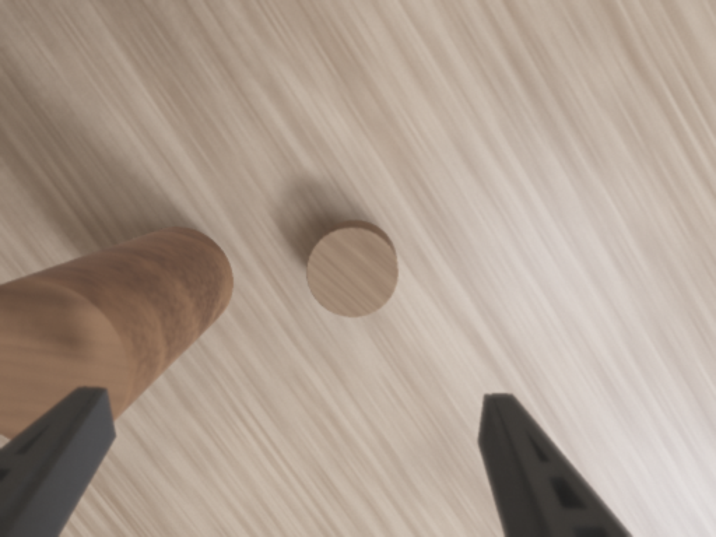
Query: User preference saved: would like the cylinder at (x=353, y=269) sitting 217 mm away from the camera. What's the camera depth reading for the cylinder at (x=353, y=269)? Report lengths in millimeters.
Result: ~186 mm
